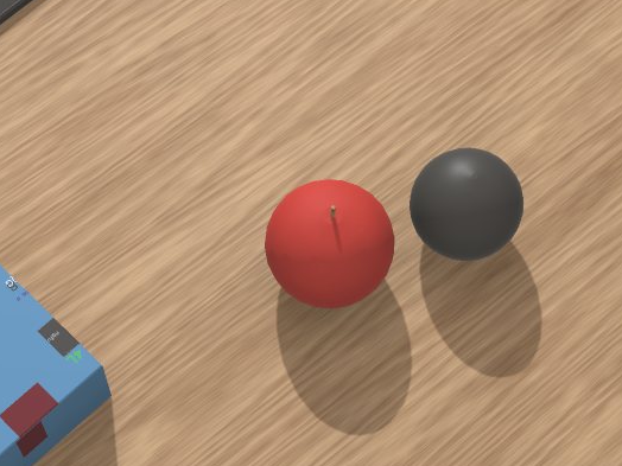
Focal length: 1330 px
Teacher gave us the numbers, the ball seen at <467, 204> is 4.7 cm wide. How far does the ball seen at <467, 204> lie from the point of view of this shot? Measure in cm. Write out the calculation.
Real size = 4.7 cm (as stated)
Edge pixels: (410, 204), (522, 204)
Size in pixels = 522 - 410 = 112 px
Depth = focal length * real size / size in pixels = 1330 * 4.7 / 112 = 55.8 cm
